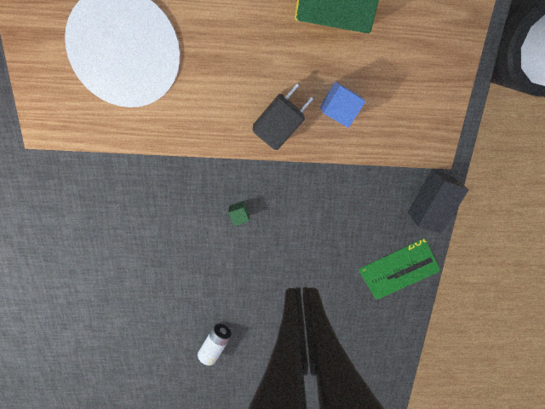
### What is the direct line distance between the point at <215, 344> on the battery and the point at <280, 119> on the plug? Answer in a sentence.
Measured point to point, the point at <215, 344> on the battery and the point at <280, 119> on the plug are 29.4 centimetres apart.

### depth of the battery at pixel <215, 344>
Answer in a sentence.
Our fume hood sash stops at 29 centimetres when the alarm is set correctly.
The distance from the camera to the battery at pixel <215, 344> is 50.4 centimetres.

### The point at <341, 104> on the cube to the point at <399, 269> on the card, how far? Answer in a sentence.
In the real scene, the point at <341, 104> on the cube and the point at <399, 269> on the card are separated by 22.6 centimetres, point to point.

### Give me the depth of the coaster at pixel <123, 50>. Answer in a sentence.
The camera is separated from the coaster at pixel <123, 50> by 37.5 centimetres.

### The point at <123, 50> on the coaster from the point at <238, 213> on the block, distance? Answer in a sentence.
A straight line from the point at <123, 50> on the coaster to the point at <238, 213> on the block would be 19.4 centimetres long.

